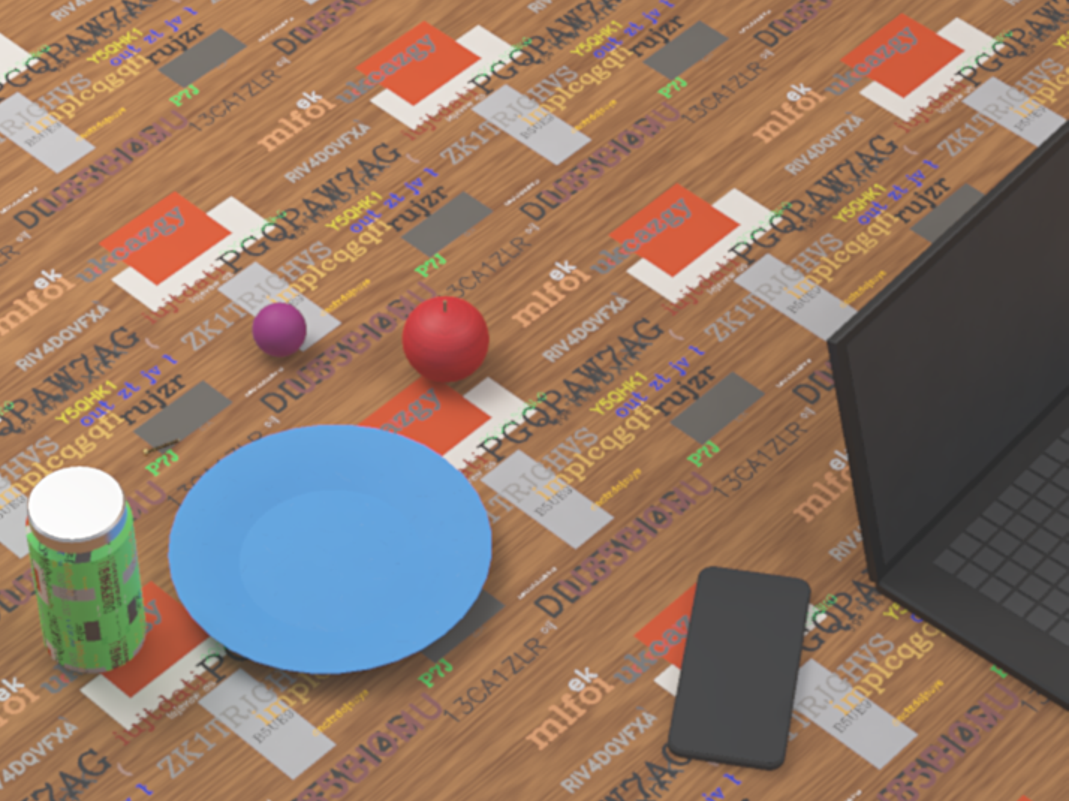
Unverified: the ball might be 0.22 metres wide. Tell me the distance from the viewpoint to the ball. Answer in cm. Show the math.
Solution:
Actual size ≈ 3.9 cm
Edge pixels: (252, 330), (306, 330)
Size in pixels = 306 − 252 = 54 px
Focal length ≈ 3330 px
Depth = focal length × actual size ÷ size in pixels = 3330 × 3.9 ÷ 54 = 240.5 cm
